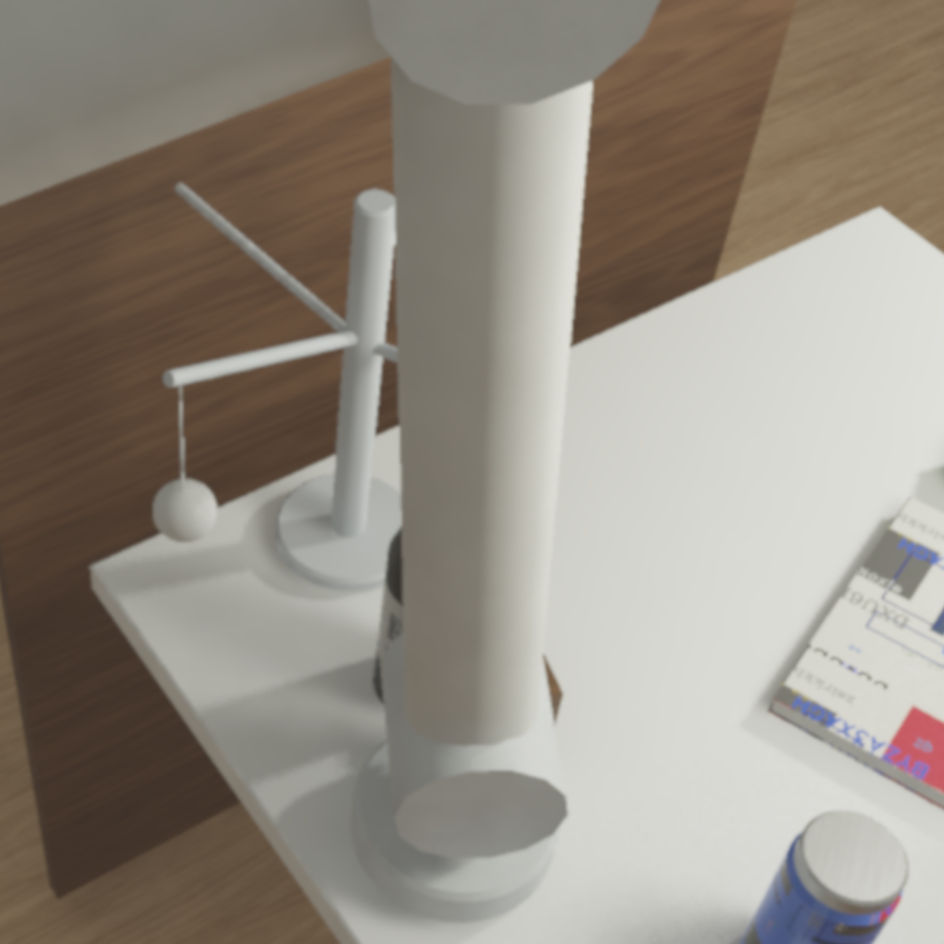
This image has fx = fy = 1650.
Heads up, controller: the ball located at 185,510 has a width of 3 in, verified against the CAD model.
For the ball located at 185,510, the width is 3 in.
